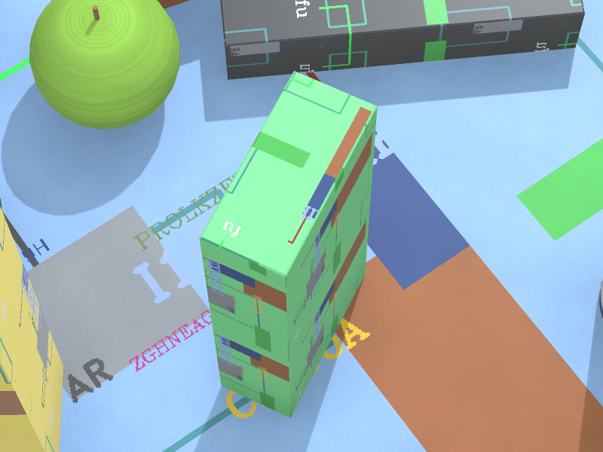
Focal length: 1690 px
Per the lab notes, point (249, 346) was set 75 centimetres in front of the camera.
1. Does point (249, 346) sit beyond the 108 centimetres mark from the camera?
No.
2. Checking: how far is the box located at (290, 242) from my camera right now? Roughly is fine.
It's 66 centimetres away.
